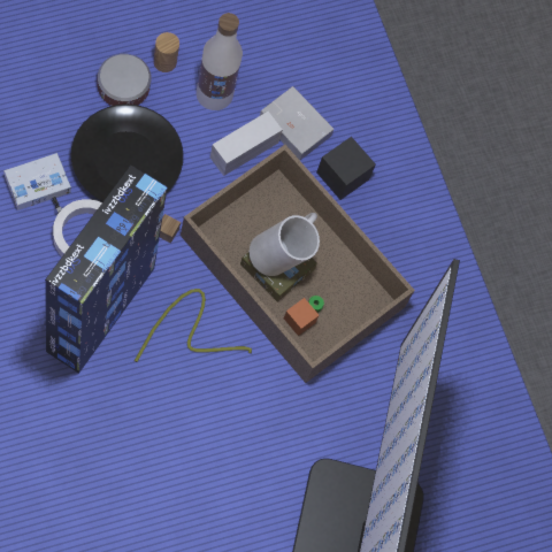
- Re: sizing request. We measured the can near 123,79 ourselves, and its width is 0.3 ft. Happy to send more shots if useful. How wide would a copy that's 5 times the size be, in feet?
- 1.5 ft.
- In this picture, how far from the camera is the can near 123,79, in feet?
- 9.6 ft.
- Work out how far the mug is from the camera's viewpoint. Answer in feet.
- 9.3 ft.
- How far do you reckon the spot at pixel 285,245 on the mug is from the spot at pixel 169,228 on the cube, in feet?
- 0.7 ft.
